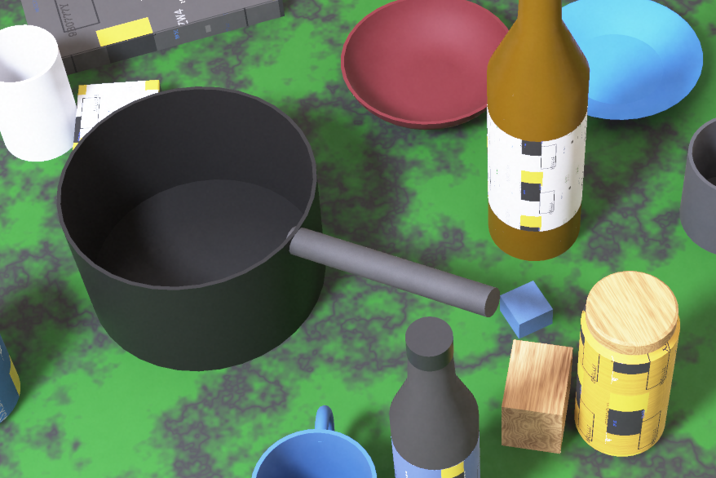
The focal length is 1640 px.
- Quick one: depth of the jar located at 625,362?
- 1.114 m, roughly.
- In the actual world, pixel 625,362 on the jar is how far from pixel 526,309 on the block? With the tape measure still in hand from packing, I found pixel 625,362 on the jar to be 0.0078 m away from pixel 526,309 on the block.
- That 0.0078 m doesn't fit this picture. I'd estimate 0.178 m.
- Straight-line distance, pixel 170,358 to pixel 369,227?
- The distance is about 0.204 m.
